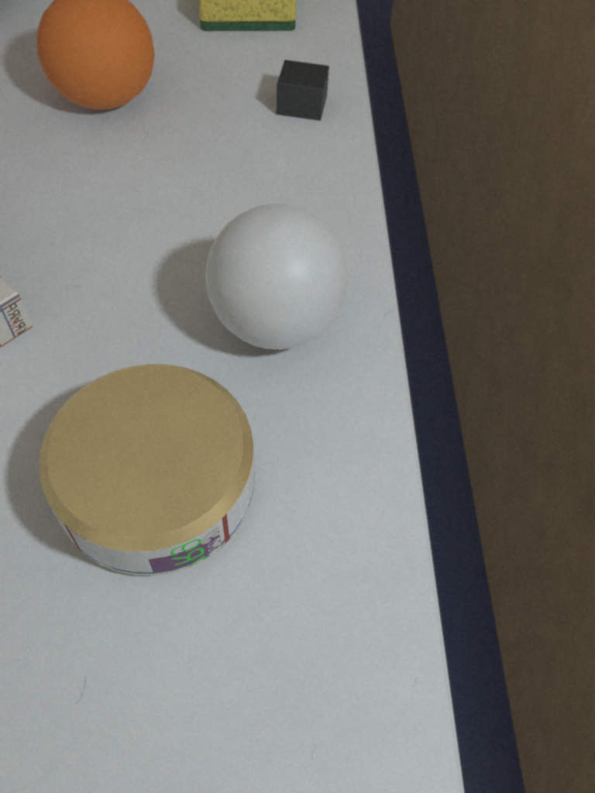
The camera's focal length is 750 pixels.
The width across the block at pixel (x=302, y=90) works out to 1.2 in.
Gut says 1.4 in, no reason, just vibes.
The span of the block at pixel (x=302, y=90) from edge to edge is 1.2 in.
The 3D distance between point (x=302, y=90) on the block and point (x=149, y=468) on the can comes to 10.6 in.
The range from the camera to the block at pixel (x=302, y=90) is 17.6 in.
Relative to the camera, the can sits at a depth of 11.5 in.
